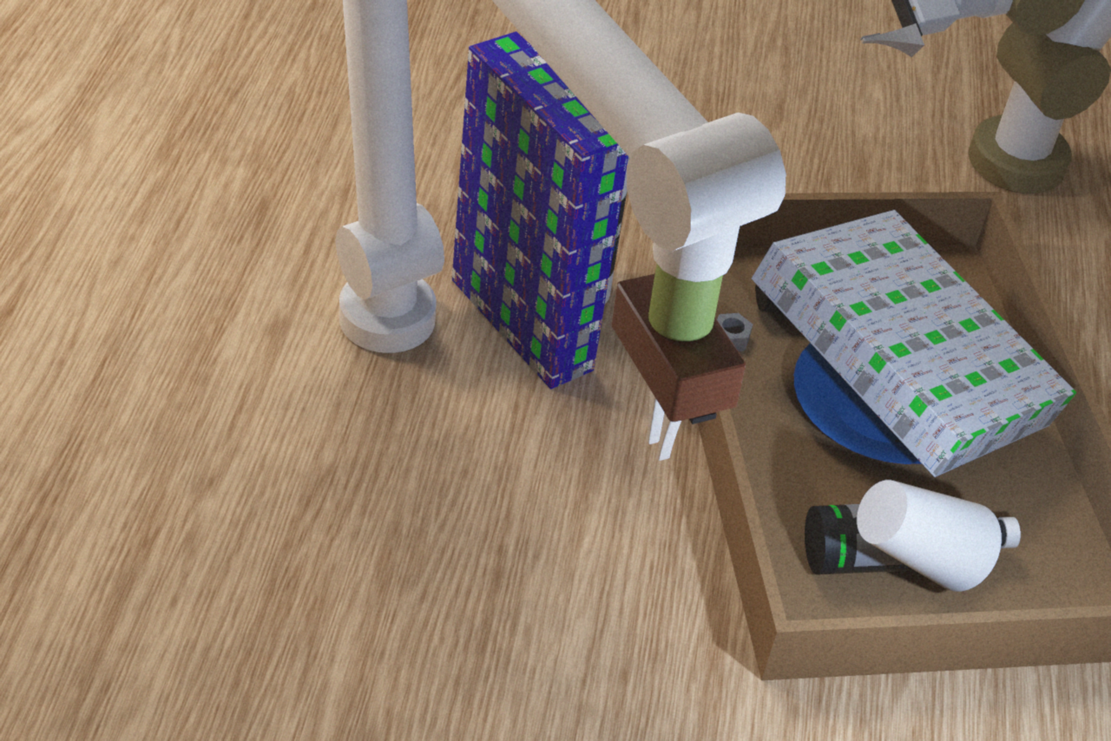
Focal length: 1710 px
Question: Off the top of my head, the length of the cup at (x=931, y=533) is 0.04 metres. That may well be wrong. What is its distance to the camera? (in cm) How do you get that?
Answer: True span: about 13.3 cm
Edges: (857, 517), (997, 556)
Span in the image = sqrt((997 - 857)^2 + (556 - 517)^2) = 145 px
Depth = focal length * true span / span in the image = 1710 * 13.3 / 145 = 156.8 cm
